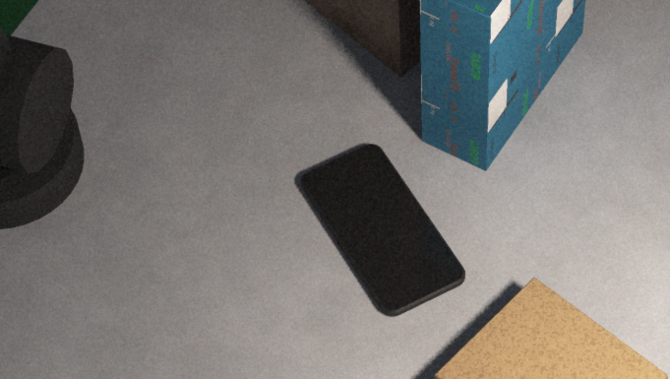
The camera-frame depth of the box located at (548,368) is 1.52 m.
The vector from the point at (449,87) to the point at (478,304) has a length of 0.17 m.
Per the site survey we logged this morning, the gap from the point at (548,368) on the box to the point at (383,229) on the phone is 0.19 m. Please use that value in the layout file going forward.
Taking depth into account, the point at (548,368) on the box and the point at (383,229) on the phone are 0.19 m apart.
